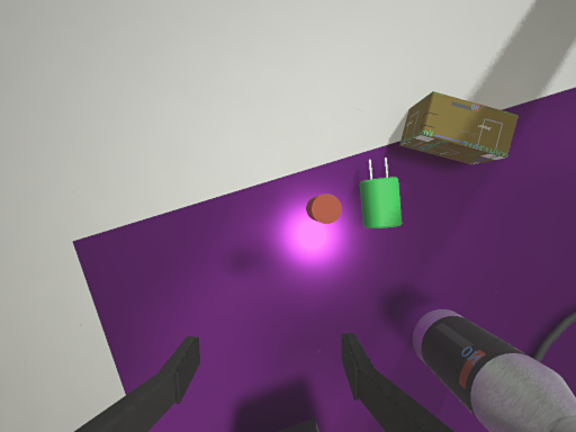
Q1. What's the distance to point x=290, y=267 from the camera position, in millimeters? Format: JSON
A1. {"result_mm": 238}

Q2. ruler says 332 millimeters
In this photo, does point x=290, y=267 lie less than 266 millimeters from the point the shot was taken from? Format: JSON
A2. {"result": false}

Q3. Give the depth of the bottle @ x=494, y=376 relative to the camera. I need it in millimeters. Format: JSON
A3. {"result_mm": 226}

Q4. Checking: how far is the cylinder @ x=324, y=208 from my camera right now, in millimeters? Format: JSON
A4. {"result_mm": 278}

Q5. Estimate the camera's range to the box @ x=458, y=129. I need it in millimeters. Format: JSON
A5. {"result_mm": 281}

